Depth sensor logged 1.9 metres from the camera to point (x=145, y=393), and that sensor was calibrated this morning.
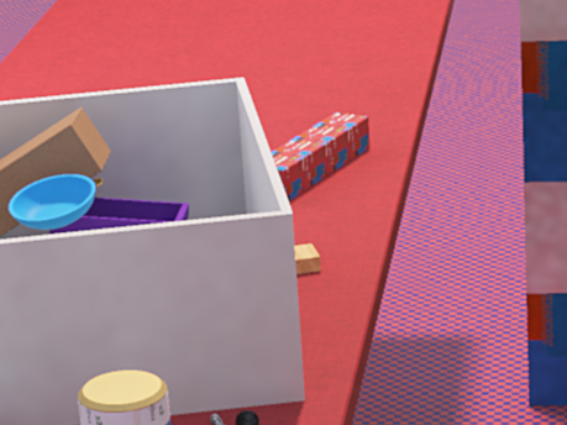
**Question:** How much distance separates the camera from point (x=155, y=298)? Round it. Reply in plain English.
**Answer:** The z-distance from the camera to point (x=155, y=298) is 2.2 metres.

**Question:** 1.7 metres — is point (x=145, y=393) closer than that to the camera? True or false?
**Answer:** False

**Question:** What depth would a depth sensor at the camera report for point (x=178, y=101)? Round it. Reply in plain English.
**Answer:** The z-distance from the camera to point (x=178, y=101) is 2.6 metres.

